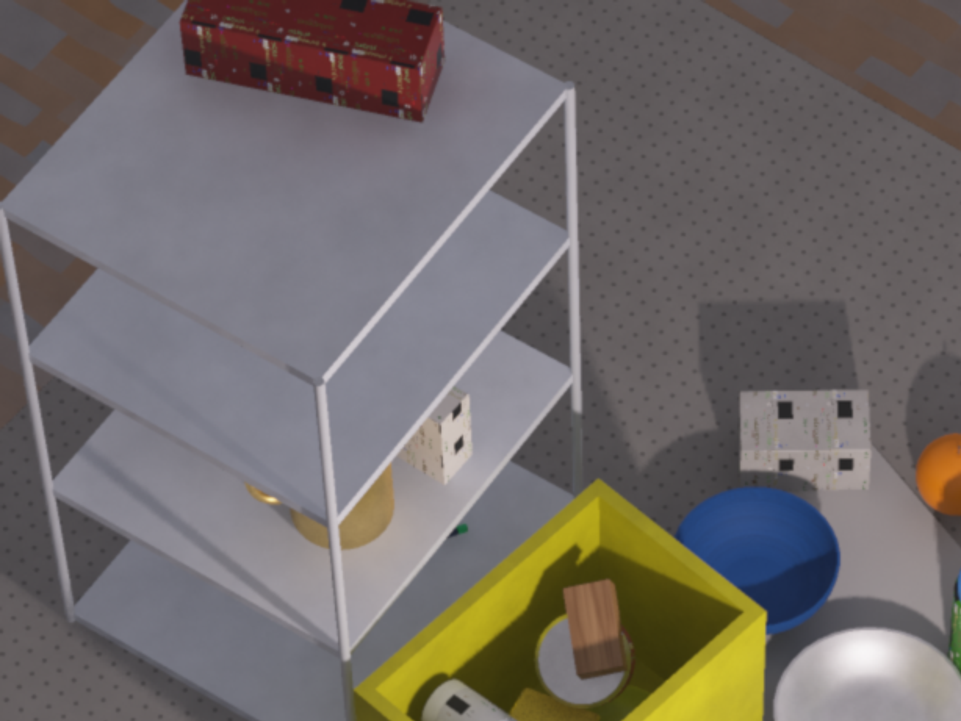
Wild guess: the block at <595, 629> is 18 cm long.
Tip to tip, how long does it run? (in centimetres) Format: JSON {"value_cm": 8}
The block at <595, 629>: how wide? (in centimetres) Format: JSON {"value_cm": 5}
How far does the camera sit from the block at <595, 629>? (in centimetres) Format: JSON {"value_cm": 441}
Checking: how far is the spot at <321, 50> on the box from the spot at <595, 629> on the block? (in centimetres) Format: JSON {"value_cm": 60}
